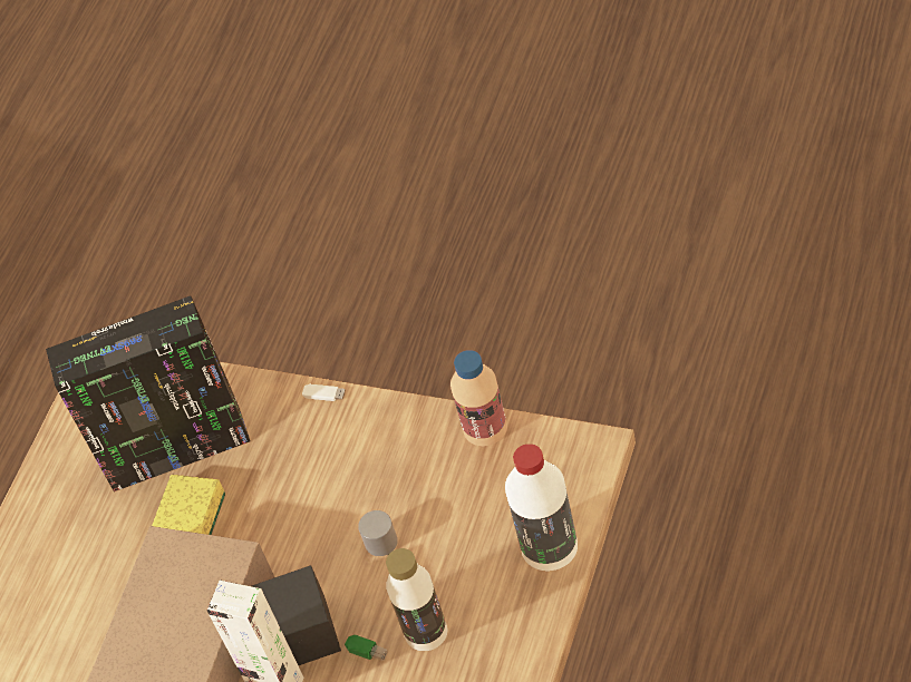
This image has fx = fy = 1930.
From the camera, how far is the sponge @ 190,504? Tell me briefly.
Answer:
The sponge @ 190,504 sits about 2.19 meters away.
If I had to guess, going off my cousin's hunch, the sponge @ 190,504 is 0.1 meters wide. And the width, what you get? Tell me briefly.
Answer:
roughly 0.07 meters
